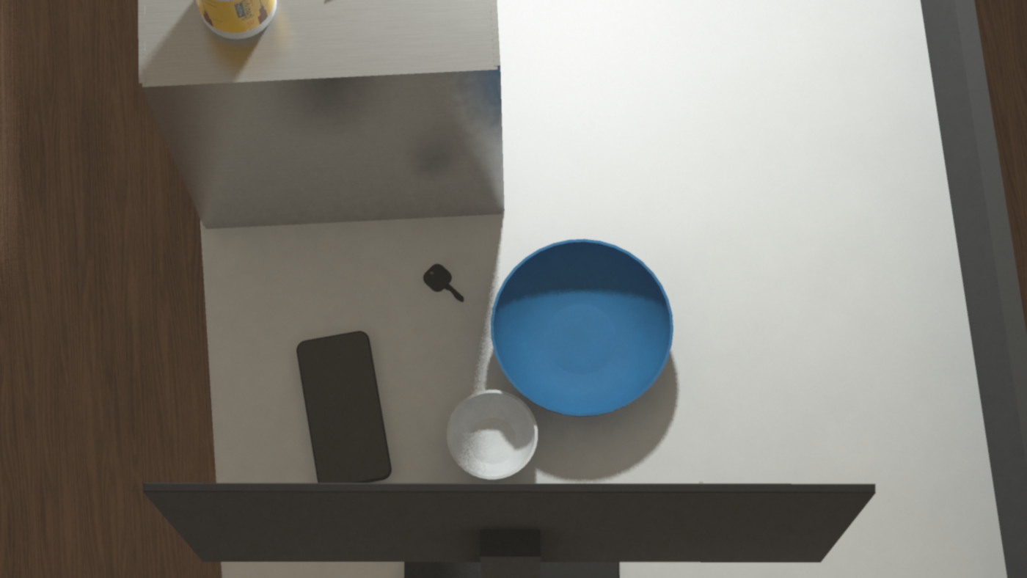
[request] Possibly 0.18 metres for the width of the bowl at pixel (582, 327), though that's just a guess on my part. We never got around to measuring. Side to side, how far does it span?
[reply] Probably around 0.19 metres.
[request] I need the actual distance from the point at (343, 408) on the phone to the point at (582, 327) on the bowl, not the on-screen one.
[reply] Looks like 0.26 metres.
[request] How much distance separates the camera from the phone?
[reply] It's 2.45 metres away.
